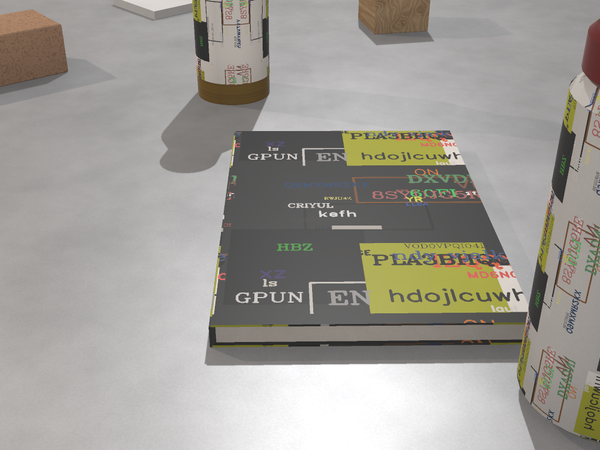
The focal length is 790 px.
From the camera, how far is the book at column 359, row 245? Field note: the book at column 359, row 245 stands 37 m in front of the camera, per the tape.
About 37.1 cm, going by the photo. Is 37 m a typo?

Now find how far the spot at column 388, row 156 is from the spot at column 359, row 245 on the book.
Around 10 cm, point to point.

